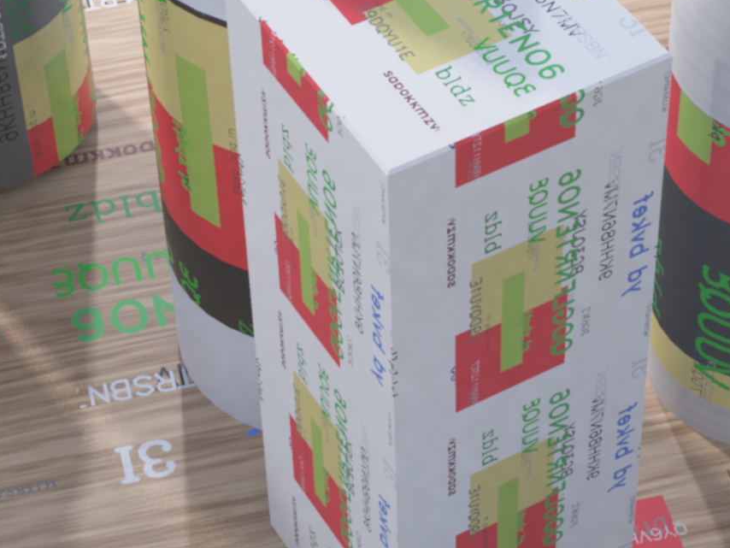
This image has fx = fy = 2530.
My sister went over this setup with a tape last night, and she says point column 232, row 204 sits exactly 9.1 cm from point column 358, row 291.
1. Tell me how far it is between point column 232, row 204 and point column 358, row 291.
9.1 cm.
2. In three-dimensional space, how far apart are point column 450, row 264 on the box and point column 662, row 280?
13.9 cm.
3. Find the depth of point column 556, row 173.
45.3 cm.
